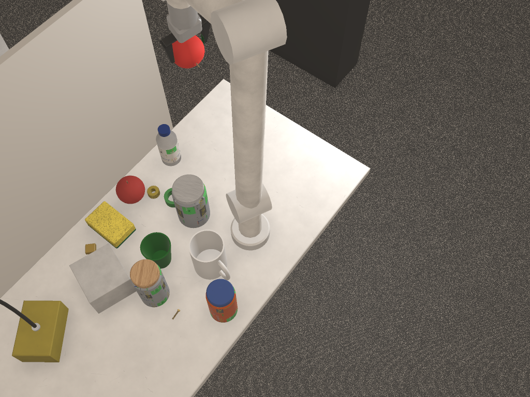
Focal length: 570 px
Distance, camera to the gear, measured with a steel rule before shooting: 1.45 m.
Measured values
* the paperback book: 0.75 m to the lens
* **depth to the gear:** 1.45 m
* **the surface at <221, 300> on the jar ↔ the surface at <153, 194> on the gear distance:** 0.39 m
